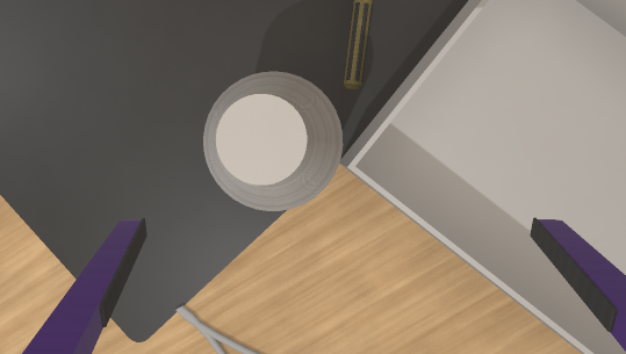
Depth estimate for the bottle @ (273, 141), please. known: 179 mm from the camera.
179 mm

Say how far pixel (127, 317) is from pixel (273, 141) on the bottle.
239 mm

